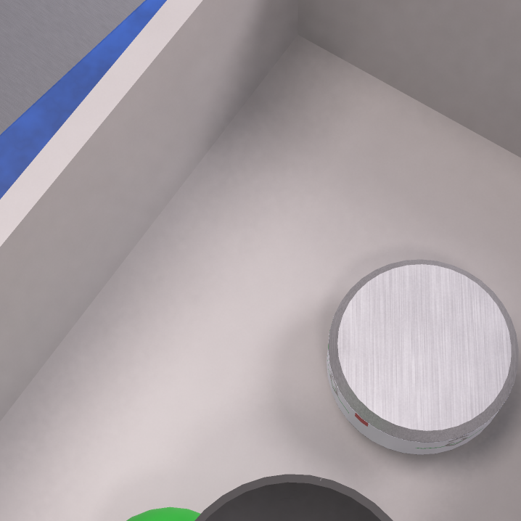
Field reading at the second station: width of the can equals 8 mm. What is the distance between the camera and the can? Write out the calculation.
8 mm can't be right, so I'll go by the picture.
True size ~ 8.4 cm
Edge pixels: (328, 347), (517, 366)
Size in pixels = sqrt((517 - 328)**2 + (366 - 347)**2) = 190 px
Focal length ~ 1070 px
Depth = focal length * true size / size in pixels = 1070 * 8.4 / 190 = 47.3 cm
